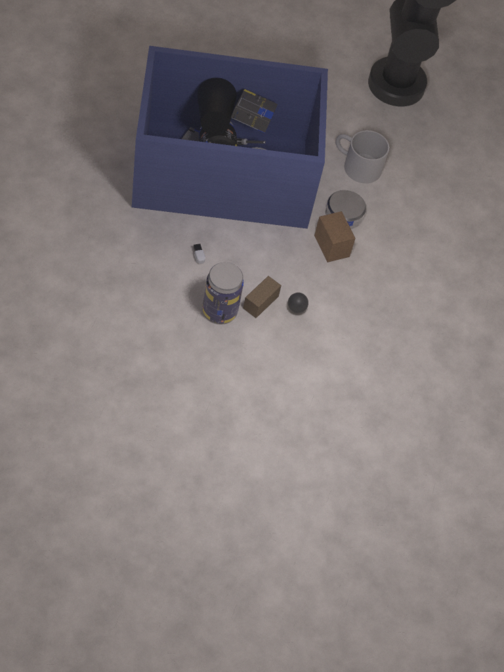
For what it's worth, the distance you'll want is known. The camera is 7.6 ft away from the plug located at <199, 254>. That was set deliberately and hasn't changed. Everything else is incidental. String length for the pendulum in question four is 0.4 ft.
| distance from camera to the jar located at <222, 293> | 7.1 ft |
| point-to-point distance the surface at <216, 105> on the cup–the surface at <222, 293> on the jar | 1.3 ft |
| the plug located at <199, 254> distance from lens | 7.6 ft |
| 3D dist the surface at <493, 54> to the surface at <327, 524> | 4 ft |
